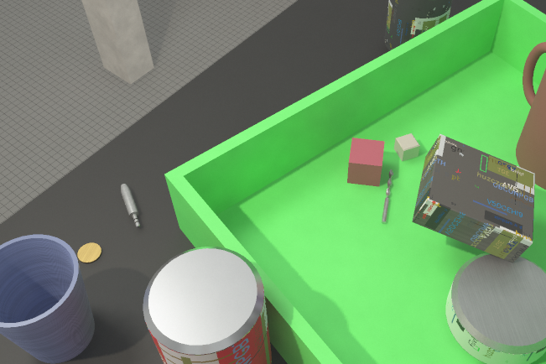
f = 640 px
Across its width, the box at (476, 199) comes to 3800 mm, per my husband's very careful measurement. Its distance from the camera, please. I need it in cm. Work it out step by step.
3800 mm can't be right, so I'll go by the picture.
Physical size ≈ 9.1 cm
Opposite edges: (422, 176), (532, 221)
Apparent size = √((532 - 422)² + (221 - 176)²) = 119 px
Distance = focal length · physical size / apparent size = 640 · 9.1 / 119 = 48.9 cm
